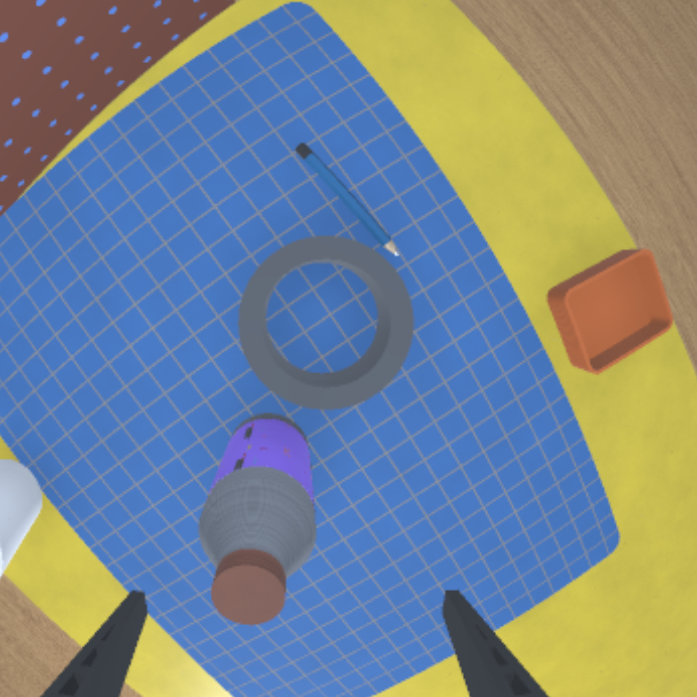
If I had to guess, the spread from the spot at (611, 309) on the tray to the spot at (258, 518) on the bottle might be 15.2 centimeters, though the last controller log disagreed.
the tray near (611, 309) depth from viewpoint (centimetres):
36.3
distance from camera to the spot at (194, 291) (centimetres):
33
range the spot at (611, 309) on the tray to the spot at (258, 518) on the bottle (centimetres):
31.2
